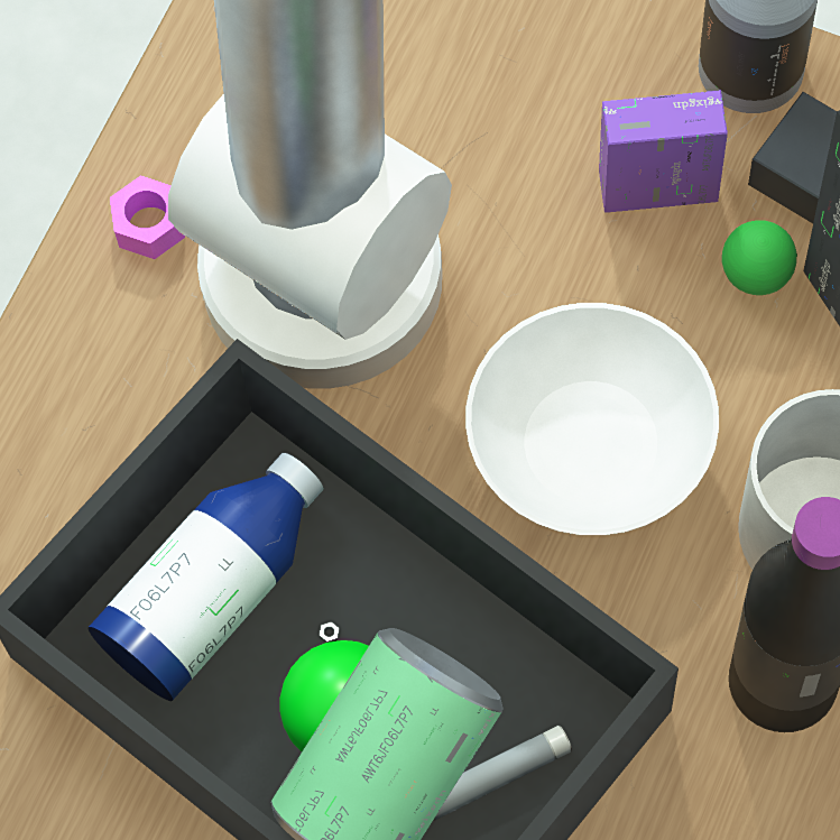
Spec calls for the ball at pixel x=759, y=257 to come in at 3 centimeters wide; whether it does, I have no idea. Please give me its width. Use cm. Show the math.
Distance from the camera ≈ 152.1 cm
Endpoints: (722, 257), (796, 257)
Size in pixels = 796 − 722 = 74 px
Focal length ≈ 2700 px
Actual size = distance from the camera × size in pixels ÷ focal length = 152.1 × 74 ÷ 2700 = 4.2 cm
